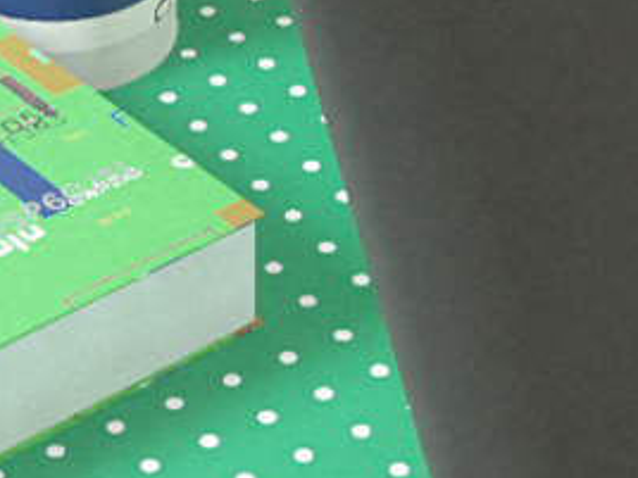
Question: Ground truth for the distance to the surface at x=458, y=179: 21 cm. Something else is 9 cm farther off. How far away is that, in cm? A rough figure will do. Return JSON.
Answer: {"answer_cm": 30}

